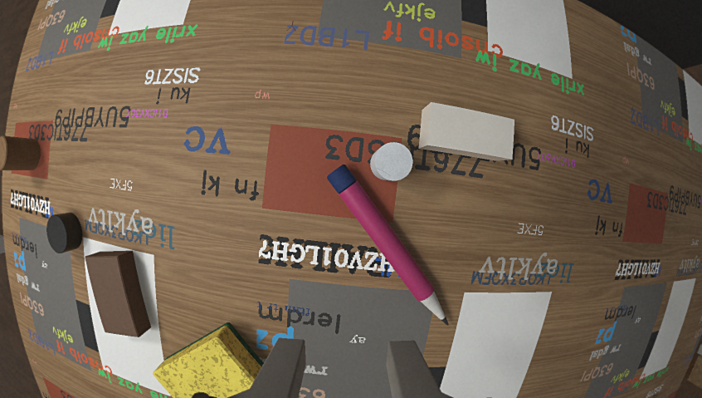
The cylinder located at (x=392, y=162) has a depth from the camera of 19 centimeters.
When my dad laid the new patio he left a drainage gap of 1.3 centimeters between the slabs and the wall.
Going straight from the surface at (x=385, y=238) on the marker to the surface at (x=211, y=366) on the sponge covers 16 centimeters.
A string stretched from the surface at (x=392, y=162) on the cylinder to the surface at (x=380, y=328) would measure 13 centimeters.
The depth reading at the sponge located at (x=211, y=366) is 19 centimeters.
